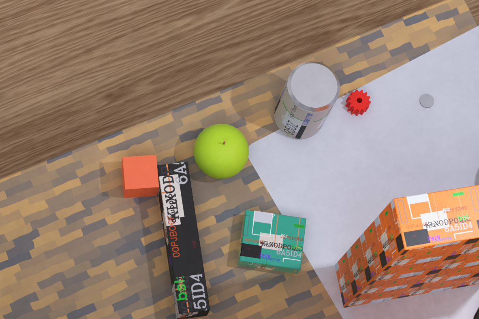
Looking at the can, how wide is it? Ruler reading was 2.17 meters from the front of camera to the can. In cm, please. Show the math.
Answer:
Depth: about 217.0 cm (from the question)
Opposite edges: (283, 88), (329, 111)
Span in pixels = sqrt((329 - 283)^2 + (111 - 88)^2) = 51 px
Focal length: about 1360 px
Physical span = depth * span in pixels / focal length = 217.0 * 51 / 1360 = 8.1 cm
